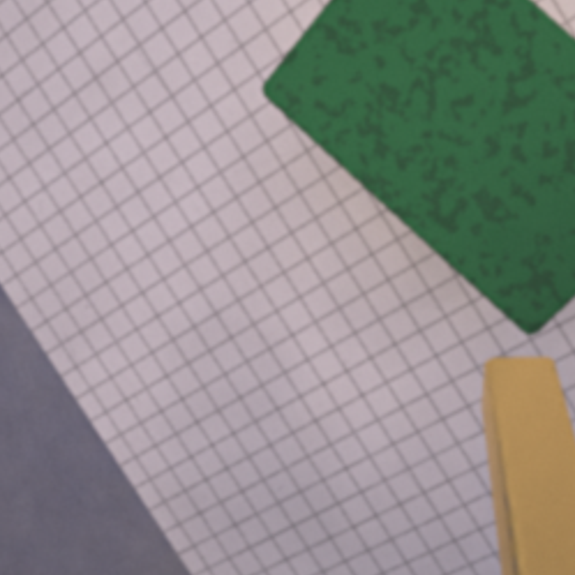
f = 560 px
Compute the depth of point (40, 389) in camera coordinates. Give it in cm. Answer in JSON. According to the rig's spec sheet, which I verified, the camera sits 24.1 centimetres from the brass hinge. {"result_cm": 154.2}
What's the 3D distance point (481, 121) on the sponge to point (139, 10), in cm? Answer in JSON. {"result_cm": 13}
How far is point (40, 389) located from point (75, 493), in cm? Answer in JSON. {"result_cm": 26.2}
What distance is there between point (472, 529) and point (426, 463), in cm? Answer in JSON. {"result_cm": 2.9}
